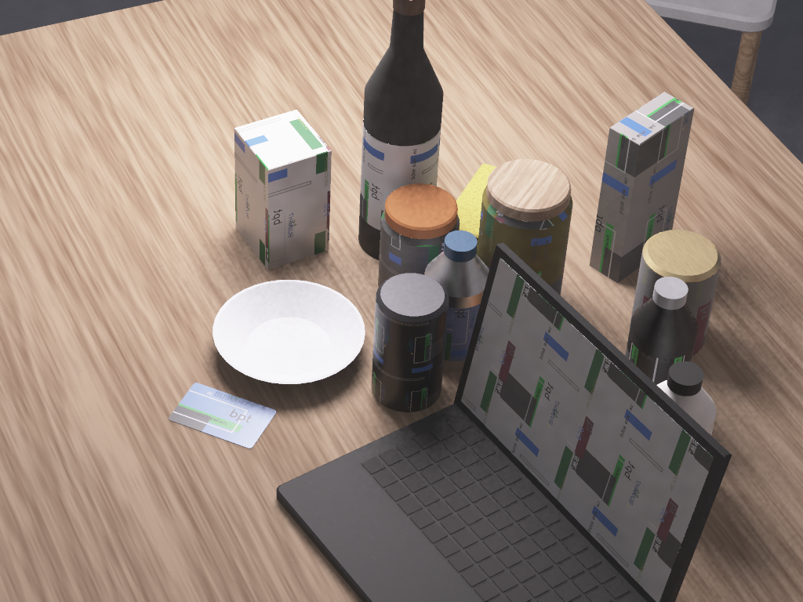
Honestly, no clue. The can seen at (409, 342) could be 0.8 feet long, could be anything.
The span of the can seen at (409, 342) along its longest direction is 0.4 feet.
